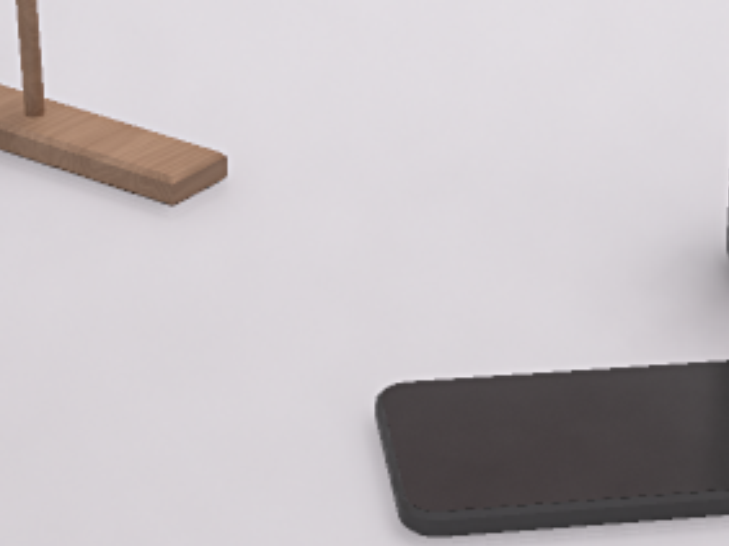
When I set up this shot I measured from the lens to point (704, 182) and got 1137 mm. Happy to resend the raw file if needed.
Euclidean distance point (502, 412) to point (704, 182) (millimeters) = 263
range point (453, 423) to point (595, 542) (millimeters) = 85
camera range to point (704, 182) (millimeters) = 1137
